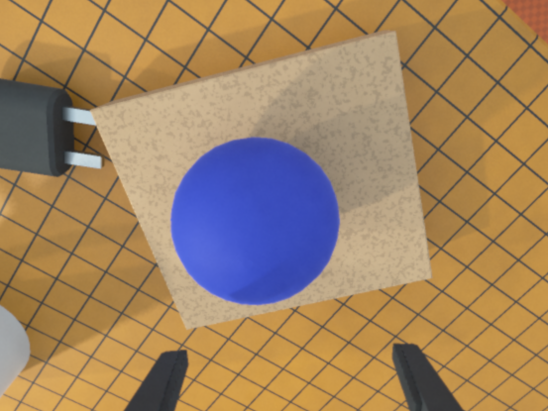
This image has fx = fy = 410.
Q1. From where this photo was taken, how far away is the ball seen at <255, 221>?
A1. 13.6 cm

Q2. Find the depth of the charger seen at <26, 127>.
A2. 19.7 cm

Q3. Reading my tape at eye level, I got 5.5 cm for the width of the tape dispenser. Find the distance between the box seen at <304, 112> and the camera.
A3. 18.3 cm

